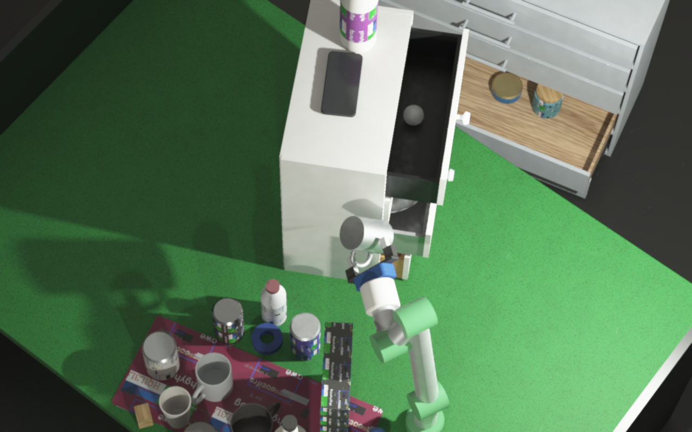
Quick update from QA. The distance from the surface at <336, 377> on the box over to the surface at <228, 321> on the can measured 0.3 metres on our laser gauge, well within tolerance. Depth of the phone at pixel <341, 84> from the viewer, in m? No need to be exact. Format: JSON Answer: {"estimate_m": 3.2}
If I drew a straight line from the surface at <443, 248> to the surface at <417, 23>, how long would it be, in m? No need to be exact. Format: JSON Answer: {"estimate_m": 0.9}
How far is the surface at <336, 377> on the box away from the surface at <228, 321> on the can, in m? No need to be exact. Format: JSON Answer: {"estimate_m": 0.3}
